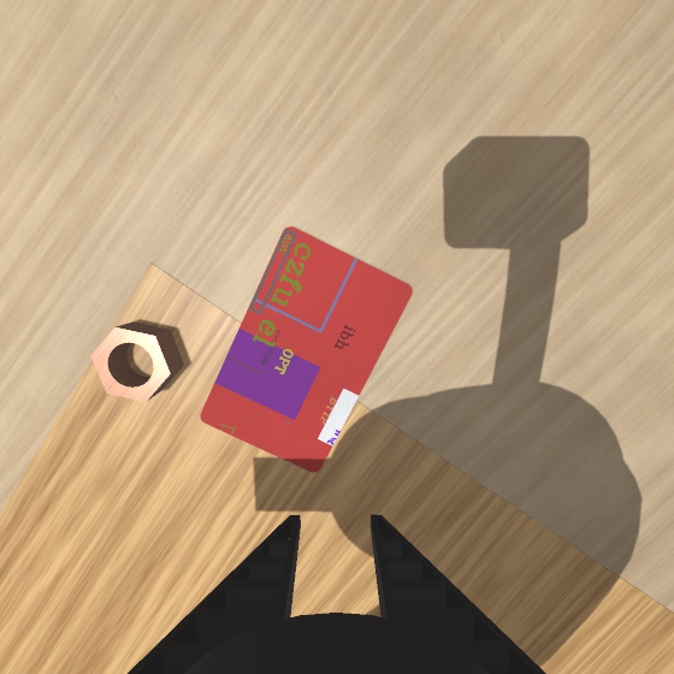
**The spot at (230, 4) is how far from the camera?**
0.144 m

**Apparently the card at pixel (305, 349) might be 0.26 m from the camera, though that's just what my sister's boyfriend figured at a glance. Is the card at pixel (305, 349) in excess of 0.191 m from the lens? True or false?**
False

